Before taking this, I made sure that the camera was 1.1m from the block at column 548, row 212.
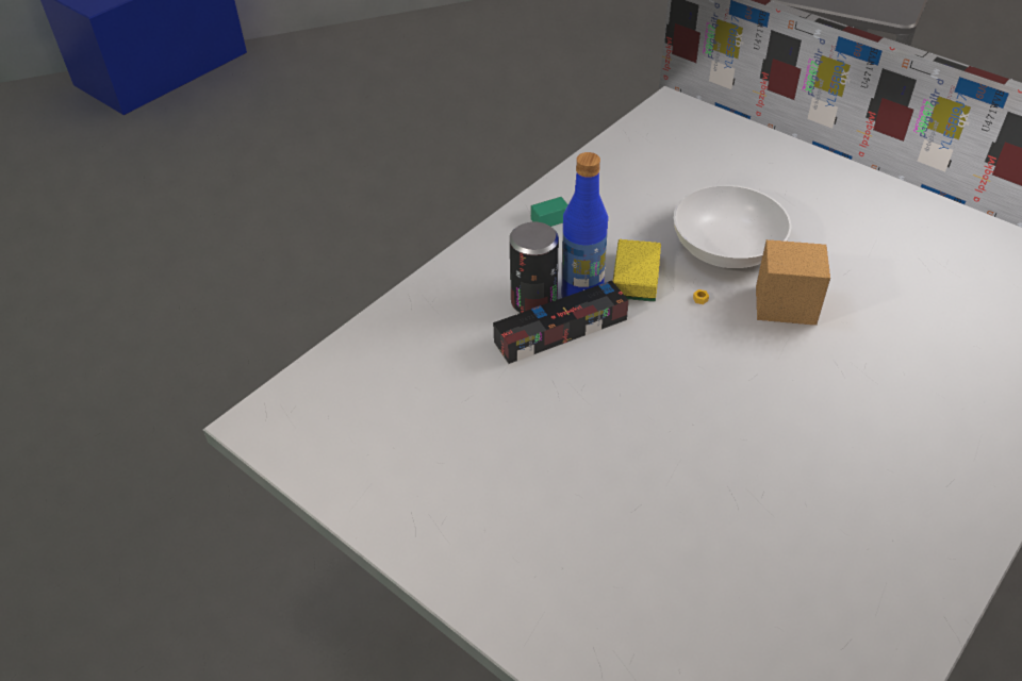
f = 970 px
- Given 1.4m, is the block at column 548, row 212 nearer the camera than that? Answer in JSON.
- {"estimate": true}
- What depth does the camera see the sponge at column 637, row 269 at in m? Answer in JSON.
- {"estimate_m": 1}
